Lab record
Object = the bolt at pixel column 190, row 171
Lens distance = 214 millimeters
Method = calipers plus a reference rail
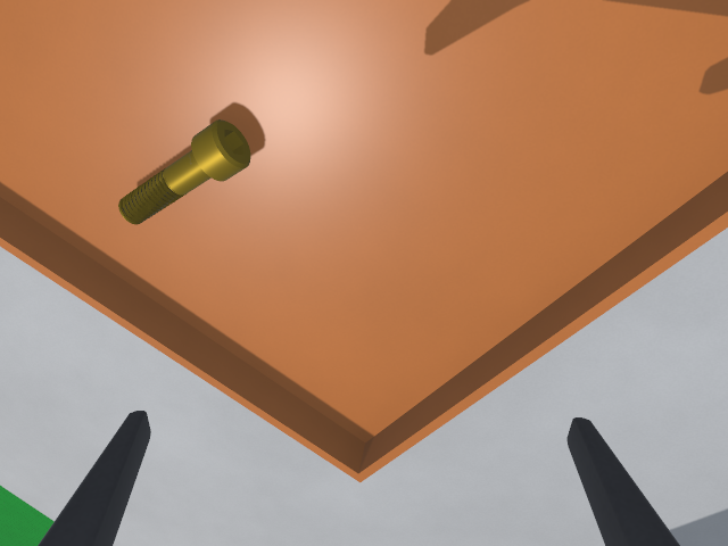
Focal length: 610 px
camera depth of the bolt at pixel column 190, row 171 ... 214 millimeters
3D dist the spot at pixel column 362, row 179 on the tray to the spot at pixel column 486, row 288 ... 65 millimeters
